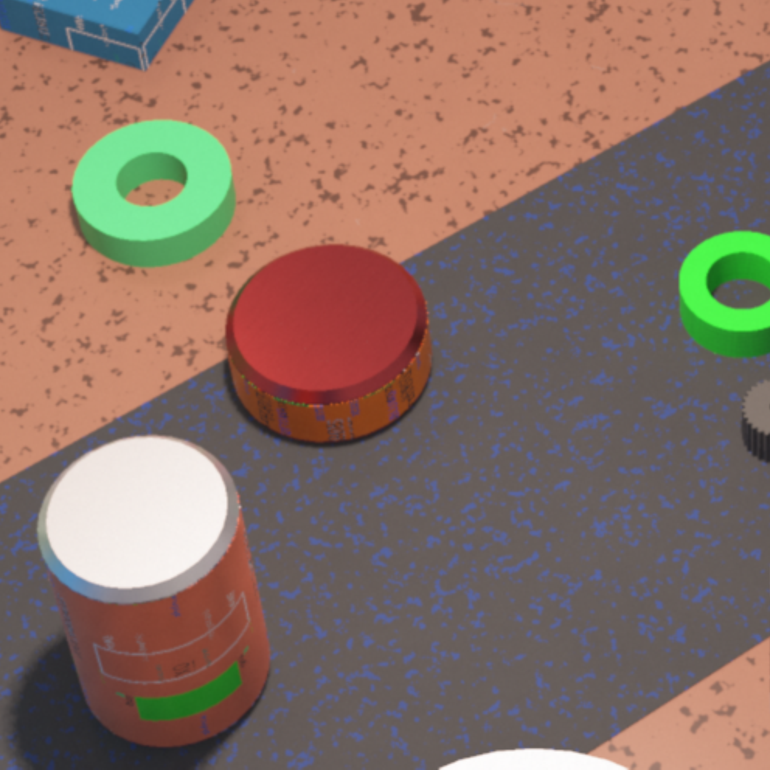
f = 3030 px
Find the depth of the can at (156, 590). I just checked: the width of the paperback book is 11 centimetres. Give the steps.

Real size ≈ 7.1 cm
Opposite edges: (63, 619), (250, 563)
Size in pixels = √((250 − 63)² + (619 − 563)²) = 195 px
Depth = focal length × real size ÷ size in pixels = 3030 × 7.1 ÷ 195 = 110.3 cm
